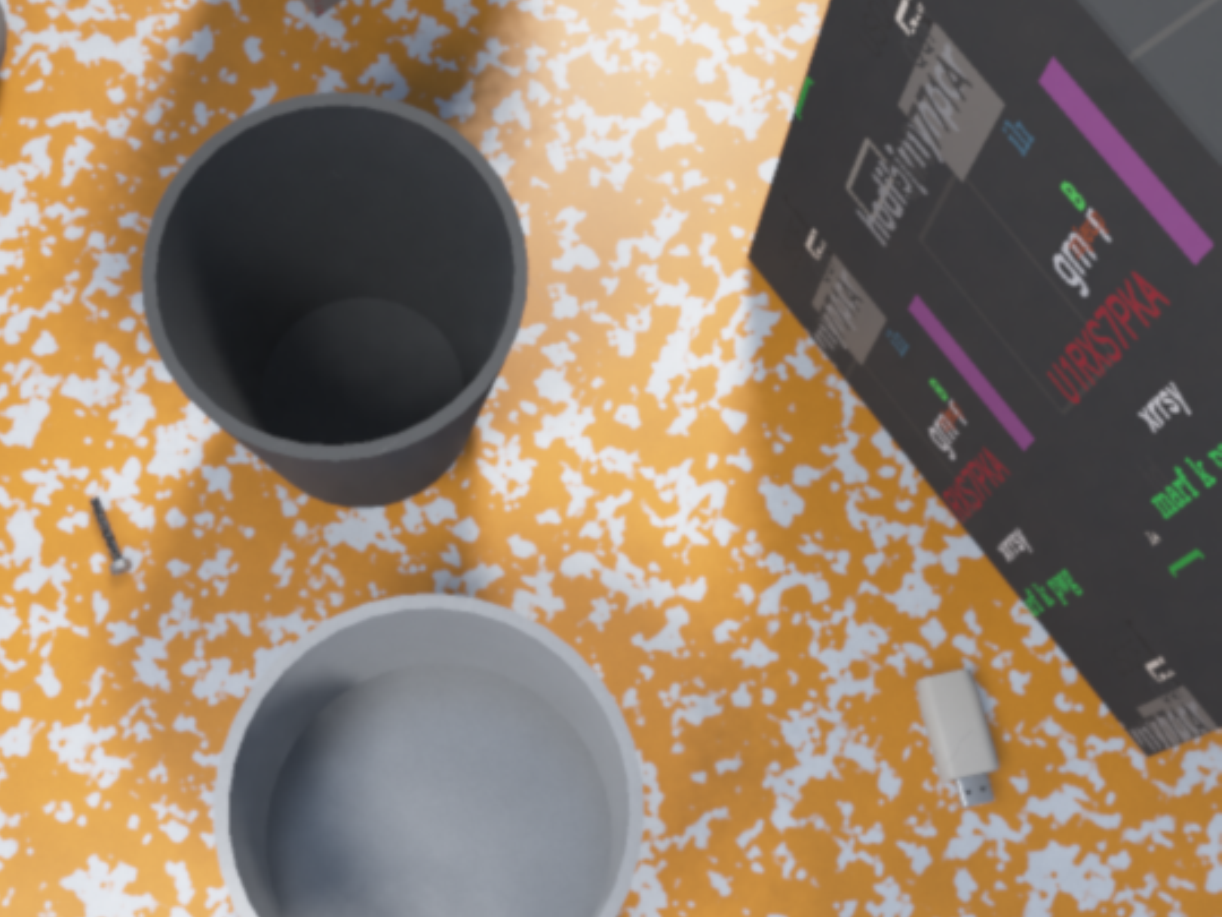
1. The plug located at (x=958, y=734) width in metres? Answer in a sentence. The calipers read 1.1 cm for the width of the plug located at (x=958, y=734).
I'll go with the given 0.011 meters.
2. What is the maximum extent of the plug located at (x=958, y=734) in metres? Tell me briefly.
0.024 meters end to end.
